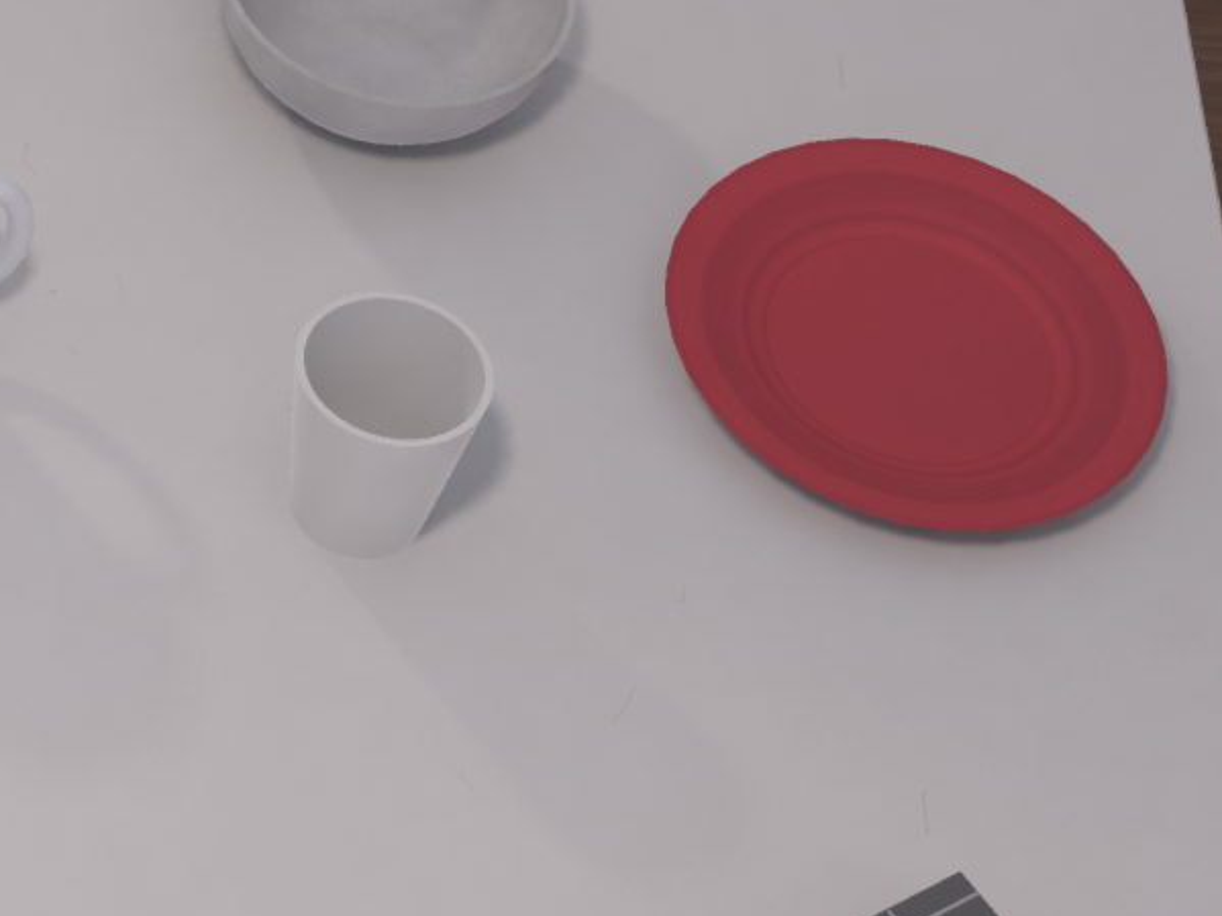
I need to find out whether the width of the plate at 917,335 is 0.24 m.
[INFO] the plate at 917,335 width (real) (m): 0.19
